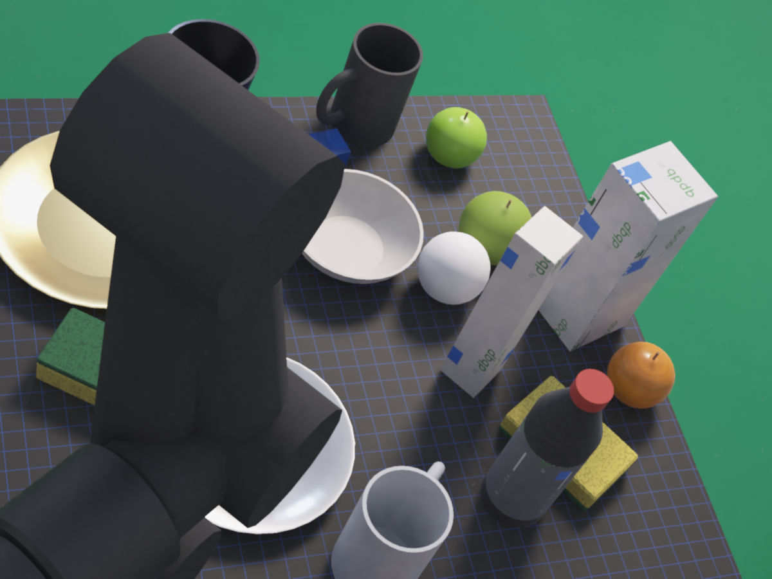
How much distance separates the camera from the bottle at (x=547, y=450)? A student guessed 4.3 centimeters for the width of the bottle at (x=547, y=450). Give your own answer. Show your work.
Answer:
Physical size ≈ 5.8 cm
Opposite edges: (520, 424), (580, 469)
Apparent size = sqrt((580 - 520)^2 + (469 - 424)^2) = 75 px
Focal length ≈ 1310 px
Distance = focal length * physical size / apparent size = 1310 * 5.8 / 75 = 101.3 cm
